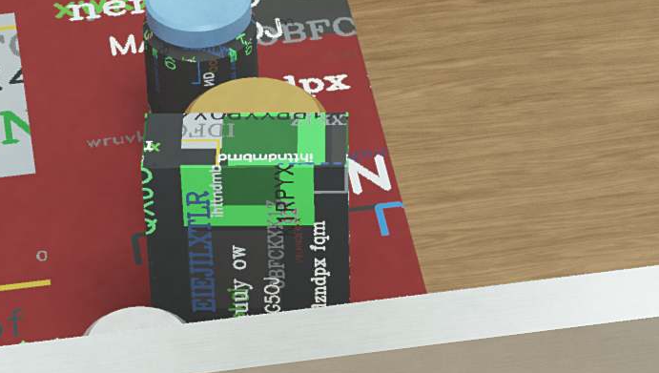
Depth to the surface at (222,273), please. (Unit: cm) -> 139.9 centimetres
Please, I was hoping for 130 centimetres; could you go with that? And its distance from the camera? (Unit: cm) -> 139.9 centimetres
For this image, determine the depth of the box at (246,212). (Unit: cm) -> 137.3 centimetres
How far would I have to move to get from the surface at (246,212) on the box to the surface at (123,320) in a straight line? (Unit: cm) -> 8.8 centimetres
